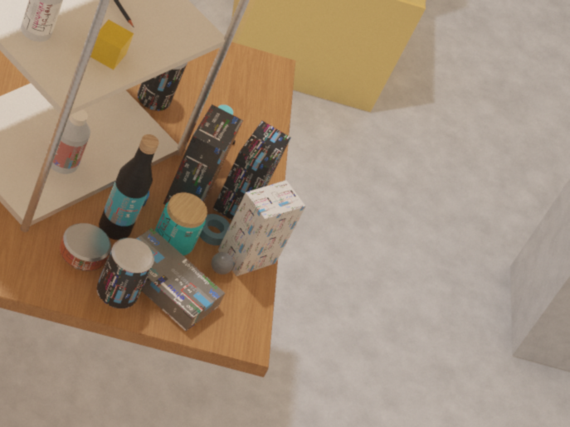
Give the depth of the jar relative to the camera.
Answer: 3.21 metres
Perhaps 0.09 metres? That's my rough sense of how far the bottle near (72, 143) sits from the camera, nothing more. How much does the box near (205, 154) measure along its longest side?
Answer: 0.16 metres
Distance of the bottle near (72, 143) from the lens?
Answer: 3.25 metres
